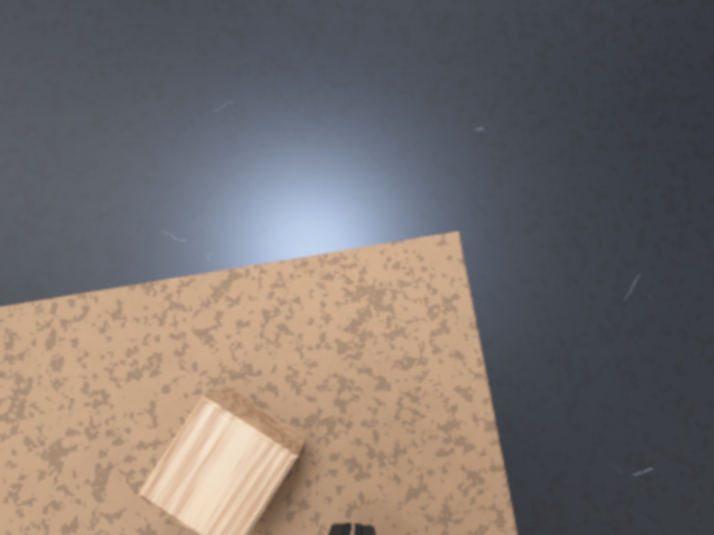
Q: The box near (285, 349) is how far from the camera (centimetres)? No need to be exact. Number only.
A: 18
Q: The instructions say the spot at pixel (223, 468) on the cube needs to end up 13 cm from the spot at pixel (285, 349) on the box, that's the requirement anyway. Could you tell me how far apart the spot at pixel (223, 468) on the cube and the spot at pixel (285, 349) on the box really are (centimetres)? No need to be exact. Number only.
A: 5
